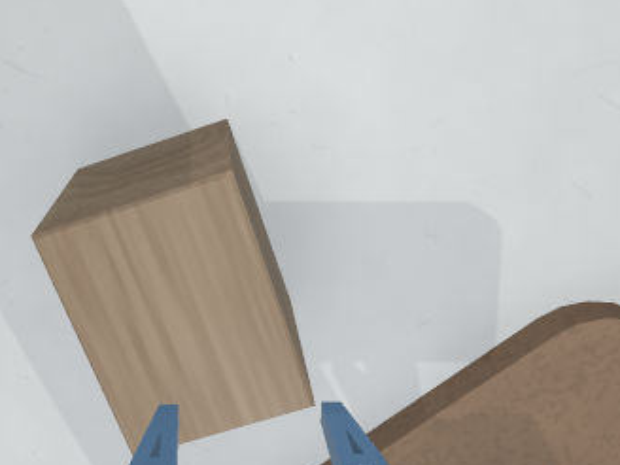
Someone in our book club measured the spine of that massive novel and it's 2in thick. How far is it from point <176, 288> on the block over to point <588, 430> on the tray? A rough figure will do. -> about 7in
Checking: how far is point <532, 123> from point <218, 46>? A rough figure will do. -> about 4in
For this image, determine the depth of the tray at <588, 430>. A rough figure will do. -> about 10in
